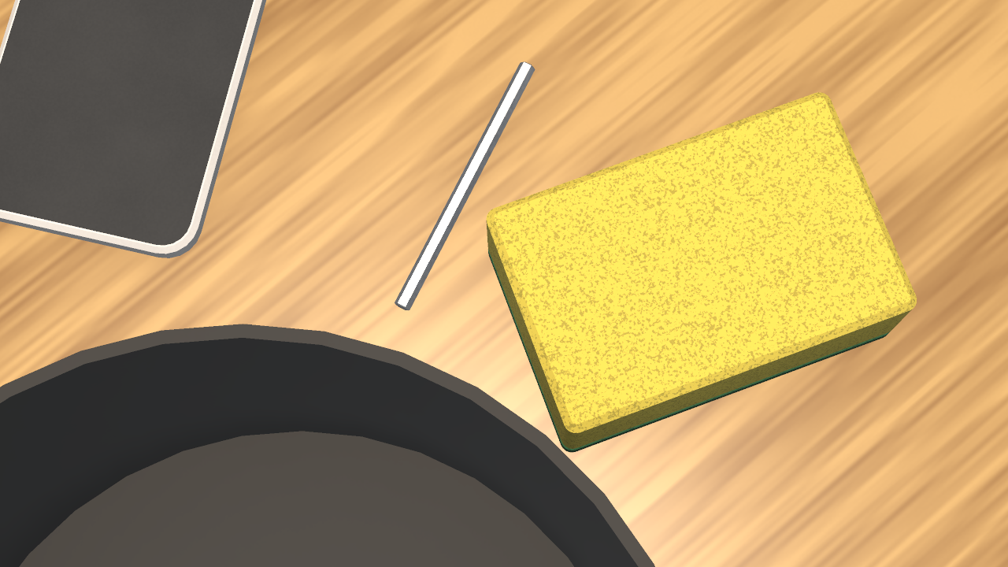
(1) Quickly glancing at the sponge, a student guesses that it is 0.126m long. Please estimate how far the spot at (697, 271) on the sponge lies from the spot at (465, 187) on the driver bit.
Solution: 0.077m
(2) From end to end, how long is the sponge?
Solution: 0.098m
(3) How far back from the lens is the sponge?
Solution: 0.467m
